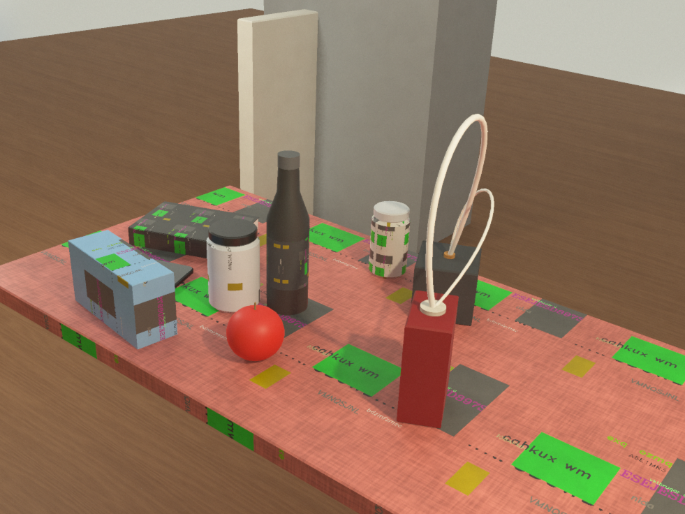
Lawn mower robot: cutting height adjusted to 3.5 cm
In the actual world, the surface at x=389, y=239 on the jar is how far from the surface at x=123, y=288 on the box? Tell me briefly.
Close to 40.7 cm.
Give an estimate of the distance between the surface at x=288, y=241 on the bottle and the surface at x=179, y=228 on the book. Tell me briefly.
Looks like 30.1 cm.
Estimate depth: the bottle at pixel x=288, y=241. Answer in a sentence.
The bottle at pixel x=288, y=241 sits about 111 cm away.
